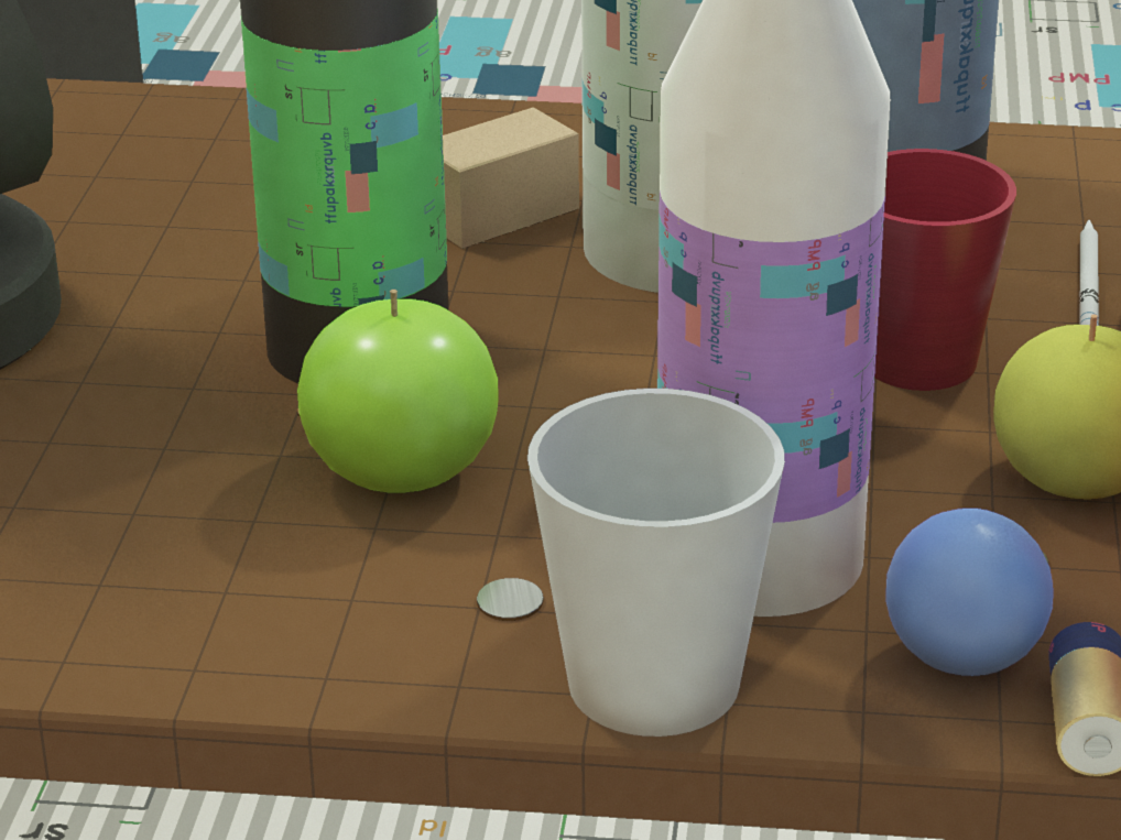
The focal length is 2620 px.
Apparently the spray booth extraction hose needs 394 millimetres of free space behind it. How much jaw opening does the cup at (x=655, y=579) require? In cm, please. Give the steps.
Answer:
Distance ≈ 84.6 cm
Edges: (542, 539), (759, 582)
Apparent size = √((759 - 542)² + (582 - 539)²) = 221 px
Physical size = distance · apparent size / focal length = 84.6 · 221 / 2620 = 7.1 cm
